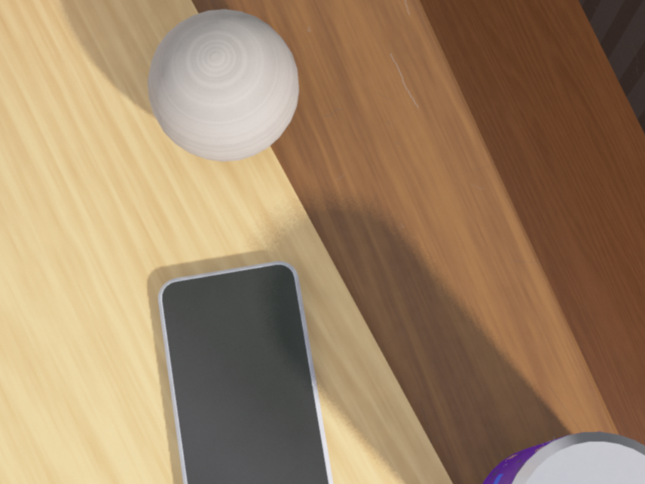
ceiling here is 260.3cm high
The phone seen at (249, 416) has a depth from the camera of 54.2cm.
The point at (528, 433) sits 54.9cm from the camera.
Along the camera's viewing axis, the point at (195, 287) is 55.6cm out.
